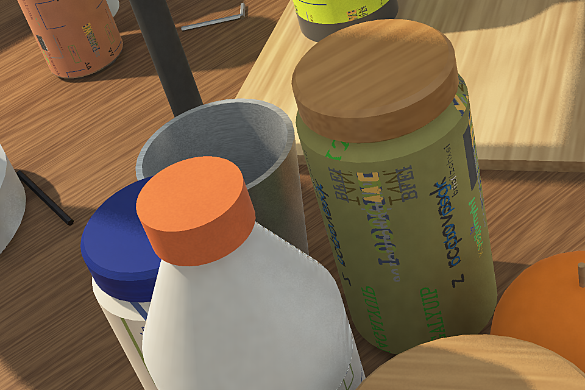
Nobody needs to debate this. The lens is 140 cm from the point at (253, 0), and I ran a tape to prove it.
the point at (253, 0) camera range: 140 cm
